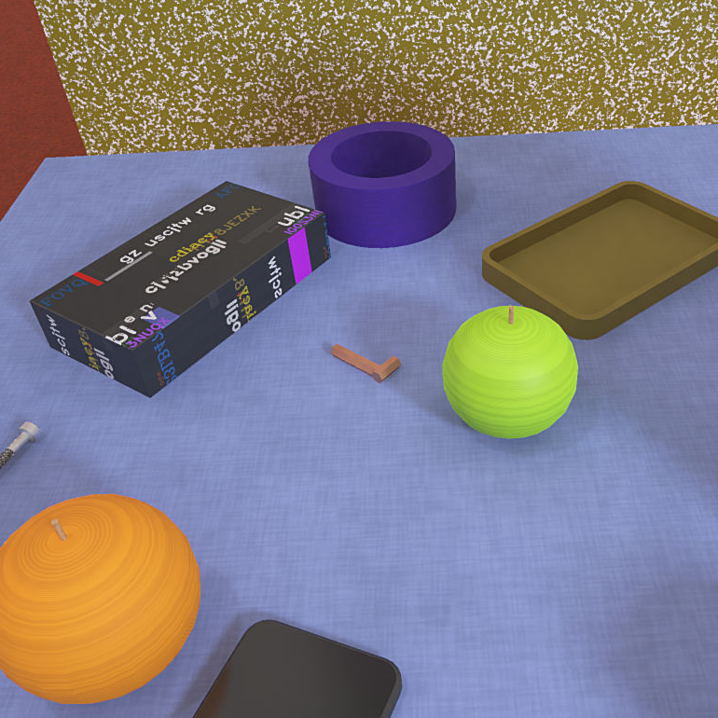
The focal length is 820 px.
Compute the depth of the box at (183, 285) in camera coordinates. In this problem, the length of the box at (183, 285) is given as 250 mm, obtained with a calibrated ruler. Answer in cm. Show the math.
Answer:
True size ≈ 25.0 cm (as stated)
Opposite edges: (74, 358), (317, 210)
Apparent size = √((317 − 74)² + (358 − 210)²) = 285 px
Distance from the camera = focal length × true size ÷ apparent size = 820 × 25.0 ÷ 285 = 71.9 cm
